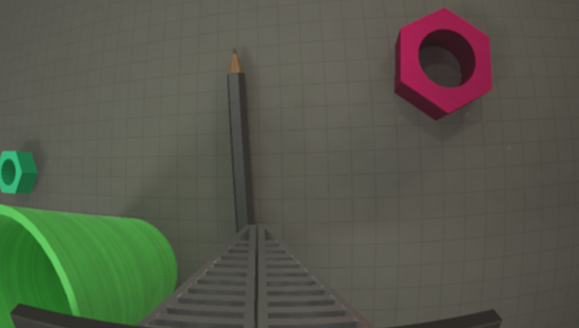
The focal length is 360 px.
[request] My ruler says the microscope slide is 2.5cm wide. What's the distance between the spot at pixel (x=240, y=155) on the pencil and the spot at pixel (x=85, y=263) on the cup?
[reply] Between the spot at pixel (x=240, y=155) on the pencil and the spot at pixel (x=85, y=263) on the cup, the distance is 7.9cm.
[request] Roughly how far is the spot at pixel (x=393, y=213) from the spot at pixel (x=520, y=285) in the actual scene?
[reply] Measured in 3D, the distance from the spot at pixel (x=393, y=213) to the spot at pixel (x=520, y=285) is 7.4cm.
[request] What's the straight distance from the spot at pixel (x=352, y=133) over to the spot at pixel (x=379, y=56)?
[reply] Between the spot at pixel (x=352, y=133) and the spot at pixel (x=379, y=56), the distance is 3.7cm.
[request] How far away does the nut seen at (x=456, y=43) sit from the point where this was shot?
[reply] The z-distance from the camera to the nut seen at (x=456, y=43) is 13.6cm.
